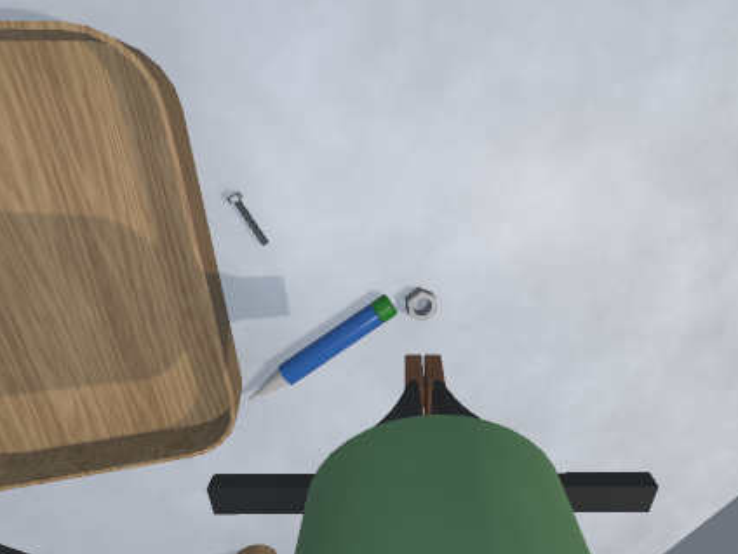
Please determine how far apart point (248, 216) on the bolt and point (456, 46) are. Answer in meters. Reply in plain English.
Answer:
roughly 0.126 meters
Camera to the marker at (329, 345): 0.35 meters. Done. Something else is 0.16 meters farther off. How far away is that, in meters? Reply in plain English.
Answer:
Going by the figure you gave, it's 0.51 meters.
